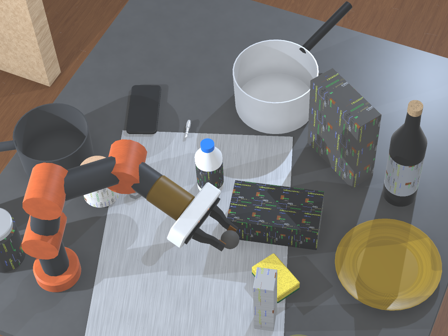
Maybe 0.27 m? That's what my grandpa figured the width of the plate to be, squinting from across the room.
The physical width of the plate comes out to 0.22 m.
